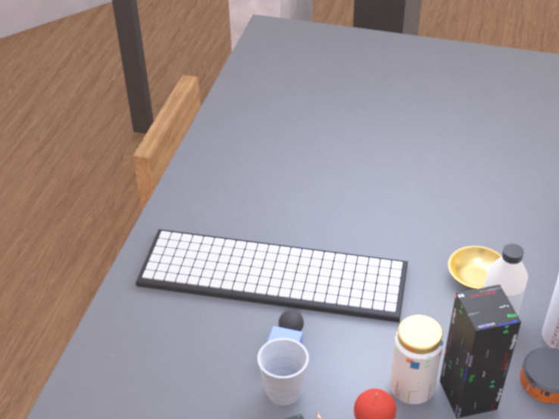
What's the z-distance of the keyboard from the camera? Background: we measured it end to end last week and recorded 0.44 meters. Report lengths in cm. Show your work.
True size ~ 44.0 cm (given)
Edge pixels: (147, 256), (403, 291)
Size in the image = sqrt((403 - 147)**2 + (291 - 256)**2) = 258 px
Focal length ~ 890 px
Distance from the camera = focal length * true size / size in the image = 890 * 44.0 / 258 = 151.8 cm
